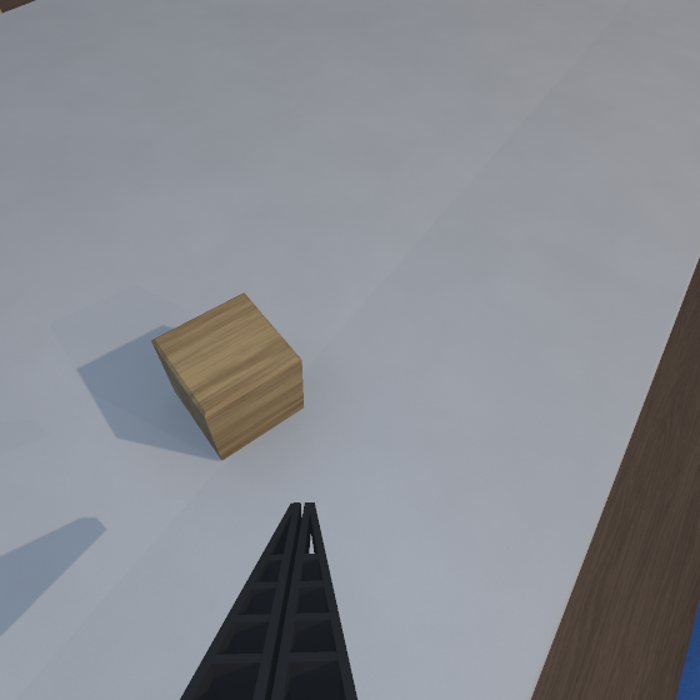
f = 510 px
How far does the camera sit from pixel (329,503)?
Approximately 208 mm.
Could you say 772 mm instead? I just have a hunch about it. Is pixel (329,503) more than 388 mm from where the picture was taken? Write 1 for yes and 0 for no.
0
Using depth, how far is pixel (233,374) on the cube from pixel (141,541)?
Approximately 74 mm.
